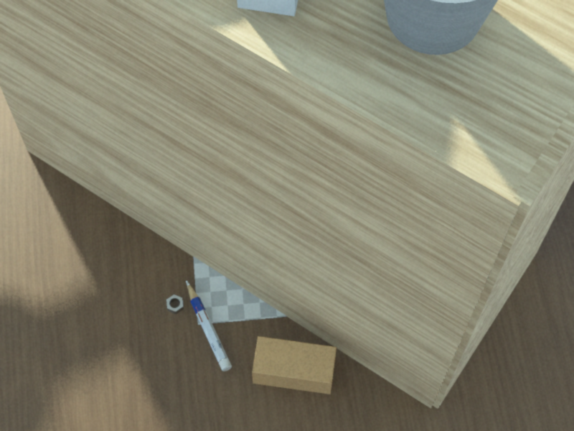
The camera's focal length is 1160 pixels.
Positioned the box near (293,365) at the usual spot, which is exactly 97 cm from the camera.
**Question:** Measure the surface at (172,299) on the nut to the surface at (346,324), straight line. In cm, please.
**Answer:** 17

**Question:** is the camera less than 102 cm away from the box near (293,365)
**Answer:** Yes.

